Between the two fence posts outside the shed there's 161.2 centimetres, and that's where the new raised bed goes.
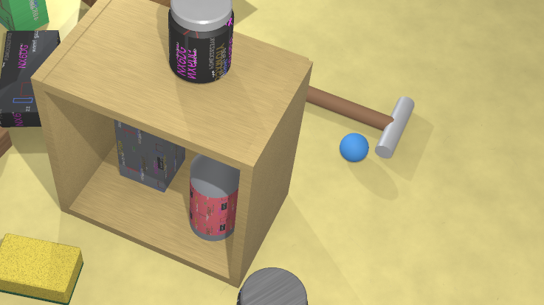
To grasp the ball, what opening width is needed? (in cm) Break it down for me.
Distance from the camera ≈ 113.5 cm
Edges: (344, 157), (364, 137)
Size in pixels = √((364 - 344)² + (157 - 137)²) = 28 px
Focal length ≈ 780 px
Actual size = distance from the camera · size in pixels / focal length = 113.5 · 28 / 780 = 4.1 cm
